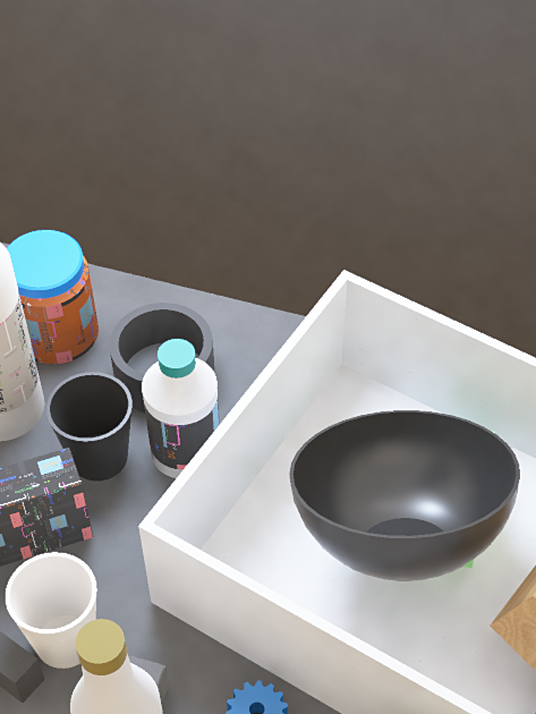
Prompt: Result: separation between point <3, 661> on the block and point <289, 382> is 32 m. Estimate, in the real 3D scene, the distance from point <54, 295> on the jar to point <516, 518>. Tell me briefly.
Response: Around 43.9 centimetres, point to point.

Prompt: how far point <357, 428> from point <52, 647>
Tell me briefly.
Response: Around 29.8 centimetres.

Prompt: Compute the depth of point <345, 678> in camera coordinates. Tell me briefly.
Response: It's 96.9 centimetres away.

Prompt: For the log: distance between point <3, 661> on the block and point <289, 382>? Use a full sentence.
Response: About 32.5 centimetres, going by the photo. Is 32 m a typo?

